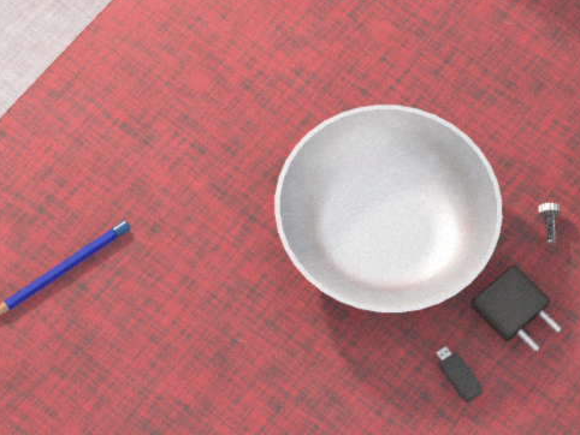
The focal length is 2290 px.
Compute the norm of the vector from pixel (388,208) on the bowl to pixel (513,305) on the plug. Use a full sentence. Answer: A string stretched from pixel (388,208) on the bowl to pixel (513,305) on the plug would measure 0.3 ft.
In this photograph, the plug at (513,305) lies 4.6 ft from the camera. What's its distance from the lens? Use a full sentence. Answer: Along the camera's viewing axis, the plug at (513,305) is 4.6 ft out.
